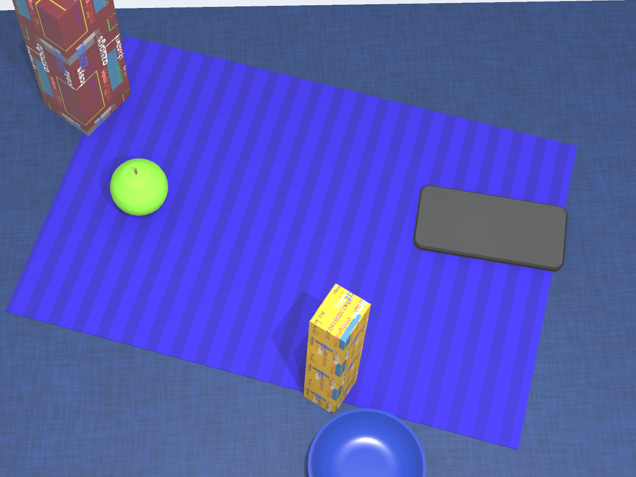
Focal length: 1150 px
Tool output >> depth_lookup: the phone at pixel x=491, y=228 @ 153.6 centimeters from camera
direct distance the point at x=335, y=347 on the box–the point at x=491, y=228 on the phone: 39.1 centimeters
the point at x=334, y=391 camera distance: 134.9 centimeters
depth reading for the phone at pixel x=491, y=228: 153.6 centimeters
